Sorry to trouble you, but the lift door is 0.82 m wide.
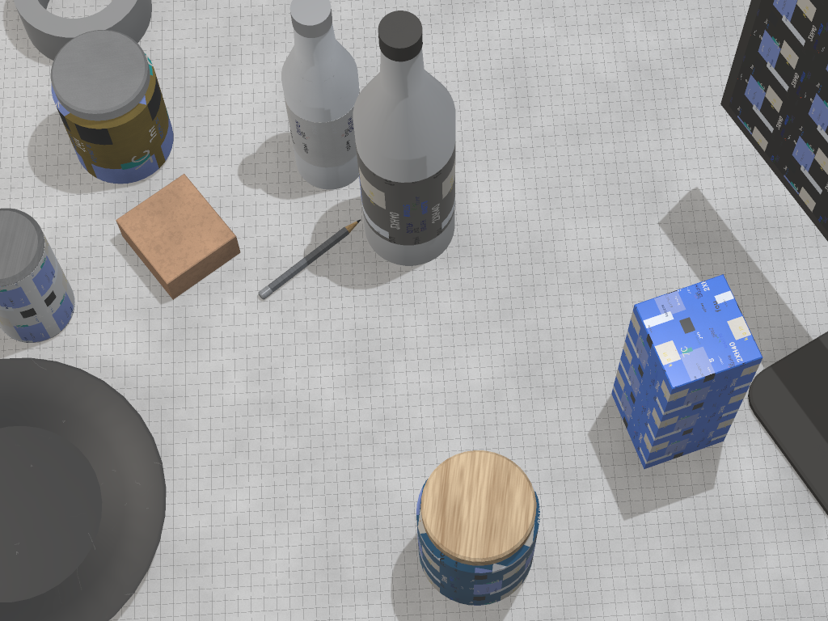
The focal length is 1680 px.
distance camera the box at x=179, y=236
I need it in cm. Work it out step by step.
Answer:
Real size ≈ 7.2 cm
Edge pixels: (142, 261), (214, 211)
Size in the image = √((214 − 142)² + (261 − 211)²) = 88 px
Depth = focal length × real size ÷ size in the image = 1680 × 7.2 ÷ 88 = 137.5 cm
